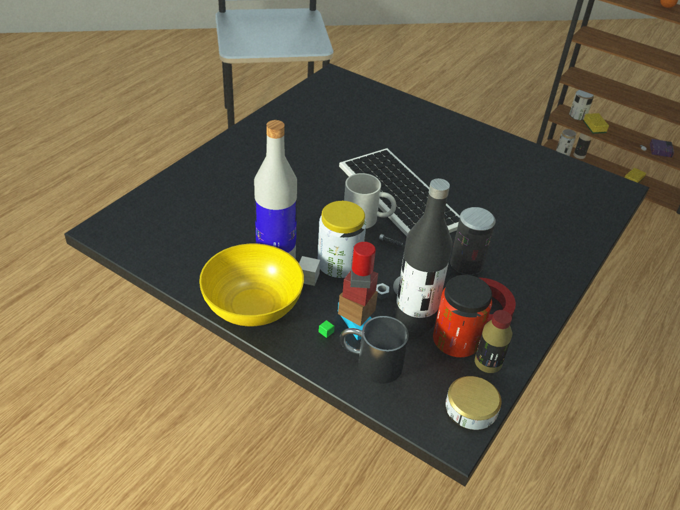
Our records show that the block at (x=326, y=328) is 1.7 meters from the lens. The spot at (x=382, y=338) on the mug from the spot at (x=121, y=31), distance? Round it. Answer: approx. 4.3 meters
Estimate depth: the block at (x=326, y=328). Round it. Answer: 1.7 meters
